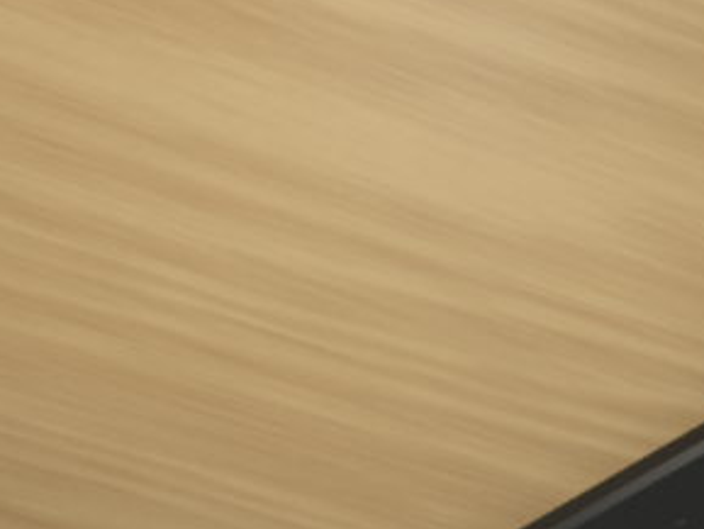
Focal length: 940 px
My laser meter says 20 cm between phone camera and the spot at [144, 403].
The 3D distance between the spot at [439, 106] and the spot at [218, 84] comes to 4 cm.
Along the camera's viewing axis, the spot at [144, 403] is 20 cm out.
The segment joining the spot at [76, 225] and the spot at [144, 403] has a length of 4.1 cm.
